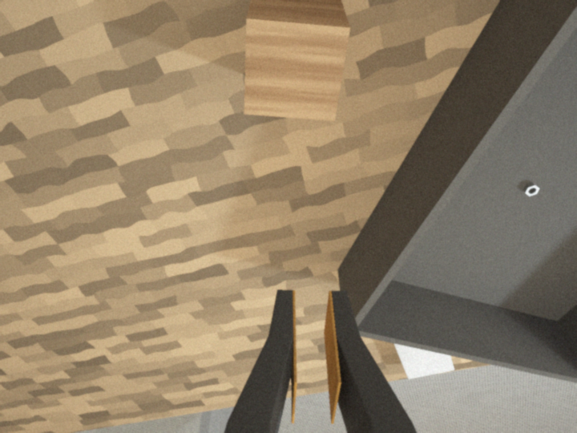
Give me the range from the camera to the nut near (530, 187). approximately 375 mm
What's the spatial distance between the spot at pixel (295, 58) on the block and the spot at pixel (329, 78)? approximately 24 mm
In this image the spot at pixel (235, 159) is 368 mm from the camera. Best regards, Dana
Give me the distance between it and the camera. 368 mm
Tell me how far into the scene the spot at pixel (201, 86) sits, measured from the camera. approximately 328 mm
